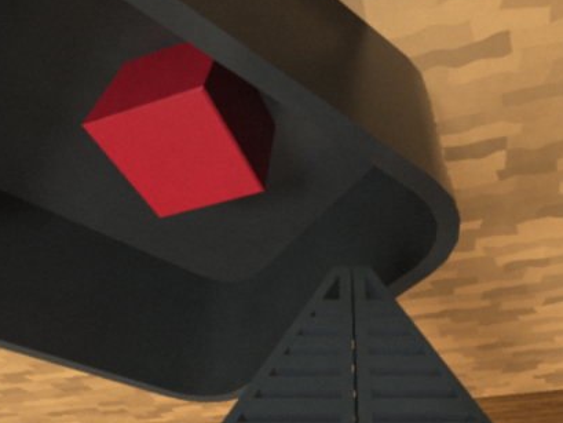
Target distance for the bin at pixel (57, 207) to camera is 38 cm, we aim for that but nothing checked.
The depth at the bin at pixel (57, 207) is 27 cm.
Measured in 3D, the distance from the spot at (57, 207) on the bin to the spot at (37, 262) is 3 cm.
